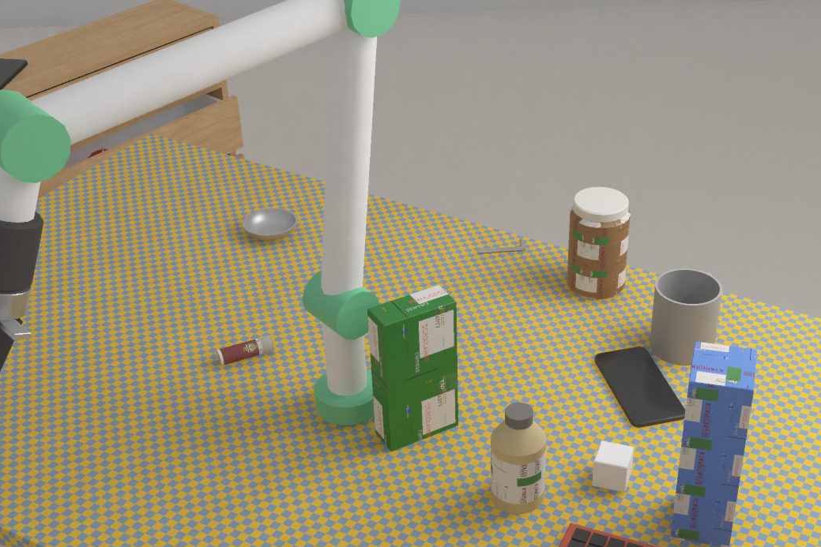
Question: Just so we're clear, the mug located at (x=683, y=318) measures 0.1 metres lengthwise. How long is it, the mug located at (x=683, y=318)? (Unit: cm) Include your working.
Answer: Actual size = 10.0 cm (from the question)
So the length is 10.0 cm.
